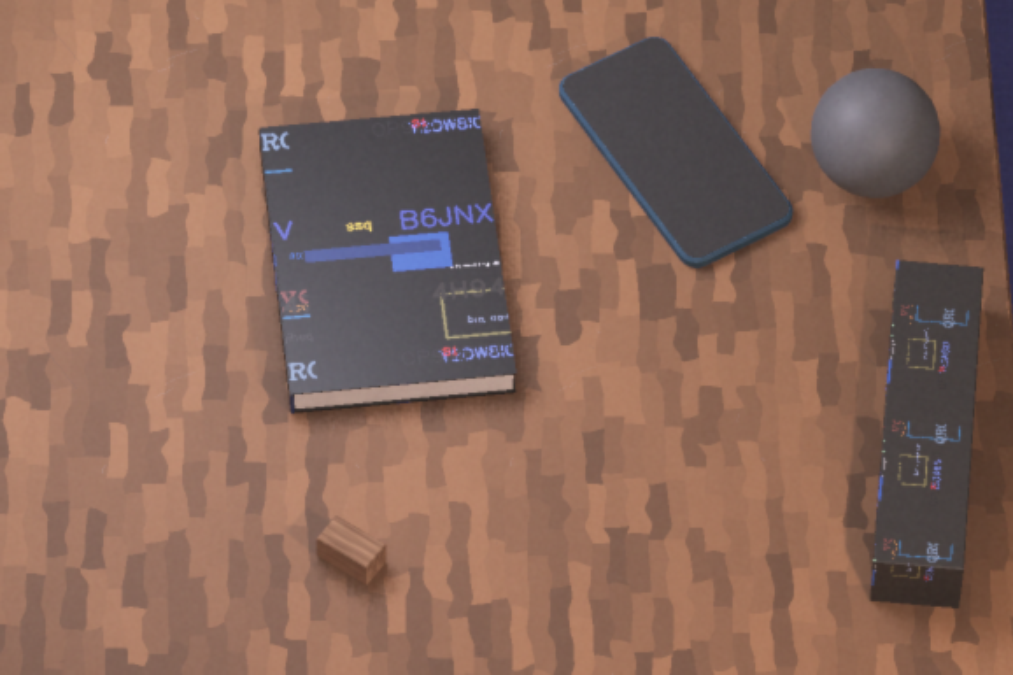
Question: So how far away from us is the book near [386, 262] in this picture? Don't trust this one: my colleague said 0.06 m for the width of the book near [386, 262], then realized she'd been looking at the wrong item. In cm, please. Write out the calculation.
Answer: Physical size ≈ 12.0 cm
Edges: (274, 273), (497, 247)
Size in the image = √((497 − 274)² + (273 − 247)²) = 225 px
Focal length ≈ 6460 px
Distance from the camera = focal length × physical size / size in the image = 6460 × 12.0 / 225 = 344.5 cm
